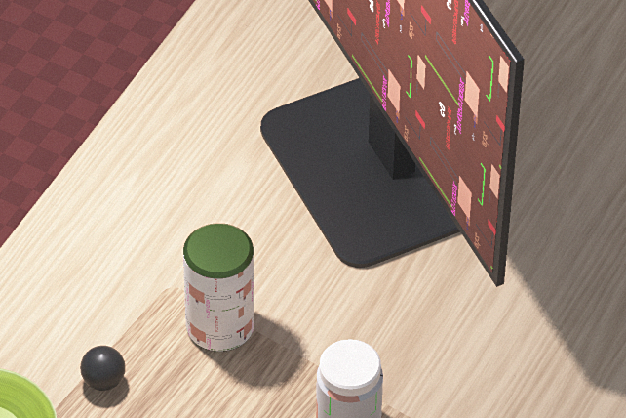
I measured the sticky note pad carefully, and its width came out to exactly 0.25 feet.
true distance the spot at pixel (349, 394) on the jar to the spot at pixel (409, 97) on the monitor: 1 foot
